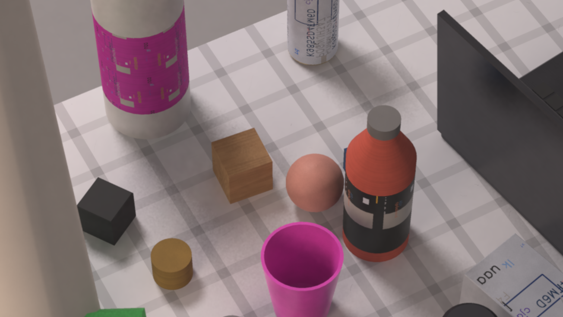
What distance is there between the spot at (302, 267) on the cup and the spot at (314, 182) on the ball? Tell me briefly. Close to 0.08 m.
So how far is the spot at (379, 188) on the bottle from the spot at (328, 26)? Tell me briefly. Roughly 0.26 m.
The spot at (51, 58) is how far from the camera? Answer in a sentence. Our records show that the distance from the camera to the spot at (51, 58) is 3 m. The depth is 3 m.
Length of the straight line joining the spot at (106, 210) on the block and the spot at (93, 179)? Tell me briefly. Straight line: 0.08 m.
